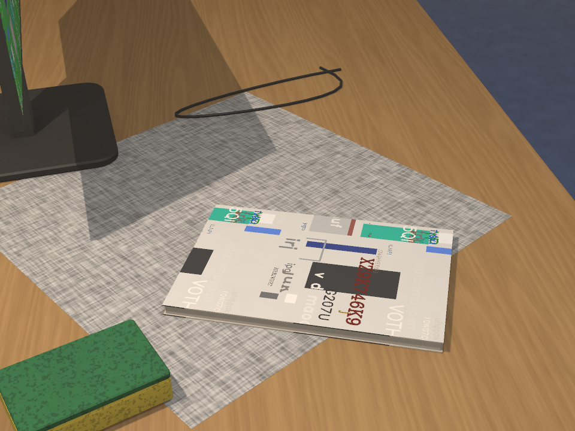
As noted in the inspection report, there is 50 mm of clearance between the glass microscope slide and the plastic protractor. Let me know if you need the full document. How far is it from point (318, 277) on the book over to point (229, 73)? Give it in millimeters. 486 mm
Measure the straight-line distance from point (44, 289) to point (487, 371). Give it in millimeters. 389 mm
